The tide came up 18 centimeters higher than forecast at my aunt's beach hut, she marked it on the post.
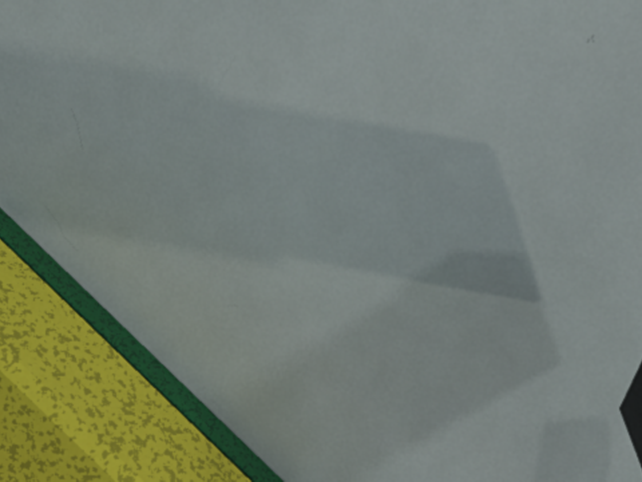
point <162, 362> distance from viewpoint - 13 centimeters.
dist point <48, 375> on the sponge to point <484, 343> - 8 centimeters.
